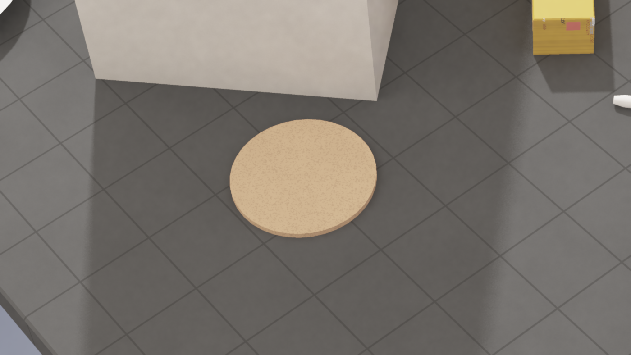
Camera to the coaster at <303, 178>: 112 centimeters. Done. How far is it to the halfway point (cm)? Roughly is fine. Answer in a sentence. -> It works out to 56 centimeters.
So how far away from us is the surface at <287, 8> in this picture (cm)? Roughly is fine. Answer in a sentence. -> That's 111 centimeters.
